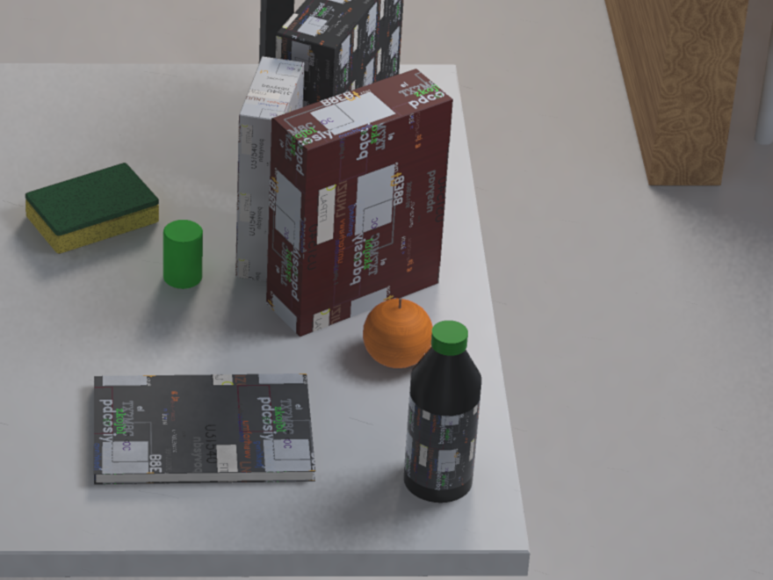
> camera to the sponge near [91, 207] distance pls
2.61 m
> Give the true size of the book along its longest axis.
0.19 m
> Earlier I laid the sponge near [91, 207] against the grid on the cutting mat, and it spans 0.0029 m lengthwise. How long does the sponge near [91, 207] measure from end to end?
That 0.0029 m doesn't fit this picture. I'd estimate 0.12 m.
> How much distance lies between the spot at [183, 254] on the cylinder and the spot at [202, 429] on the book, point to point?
0.21 m
